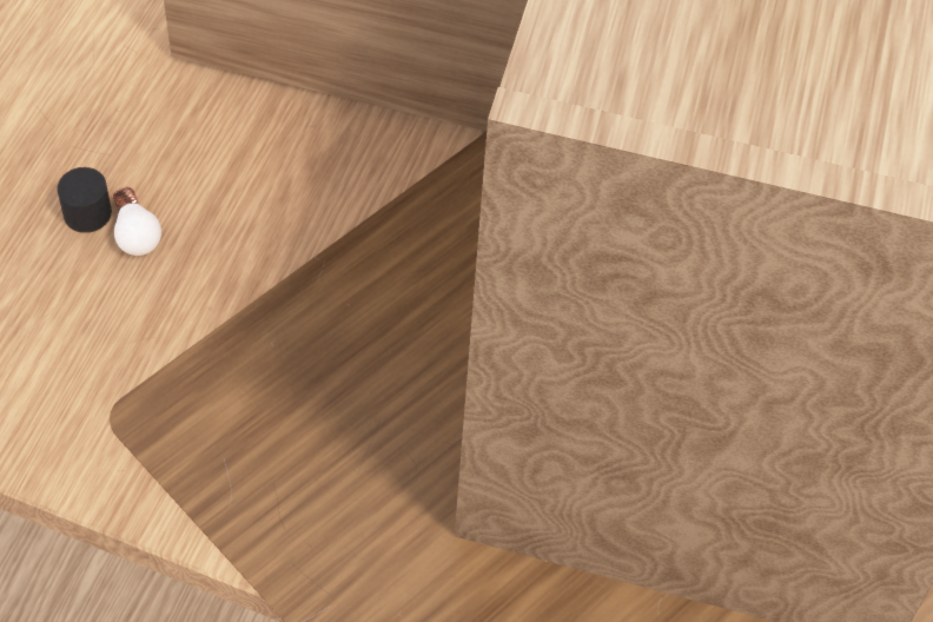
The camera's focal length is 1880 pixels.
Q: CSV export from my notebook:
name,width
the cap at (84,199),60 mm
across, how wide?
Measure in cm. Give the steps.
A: True size ≈ 6.0 cm (from the question)
There's nothing to calculate: the width is 6.0 cm.
